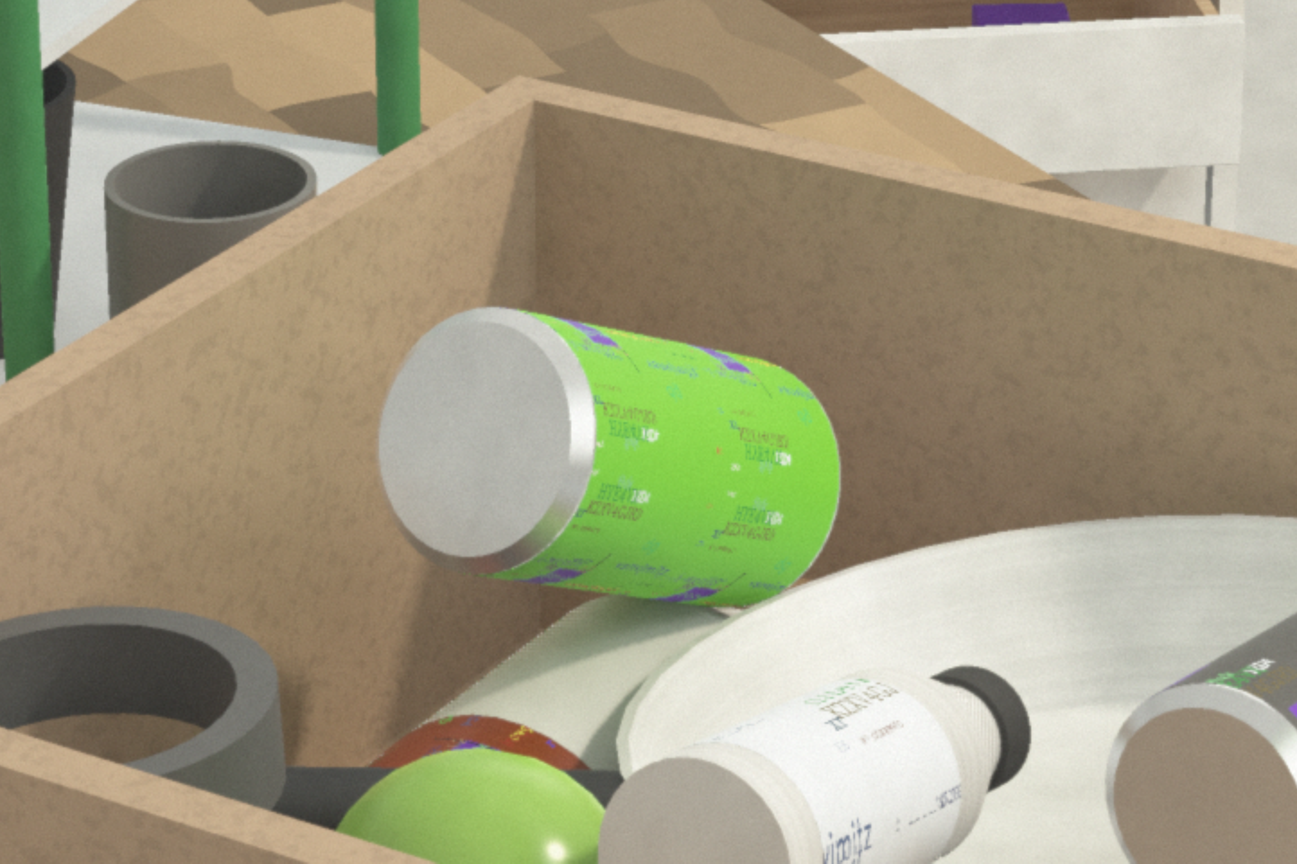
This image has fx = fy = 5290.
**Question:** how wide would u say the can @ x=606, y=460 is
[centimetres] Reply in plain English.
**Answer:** I'd put it at 6.5 cm.

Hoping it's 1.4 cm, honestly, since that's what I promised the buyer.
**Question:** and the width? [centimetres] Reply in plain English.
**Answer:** I'd say 6.5 cm.

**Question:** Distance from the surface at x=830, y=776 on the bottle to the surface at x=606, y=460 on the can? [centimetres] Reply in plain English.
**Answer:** That's roughly 16.4 cm.

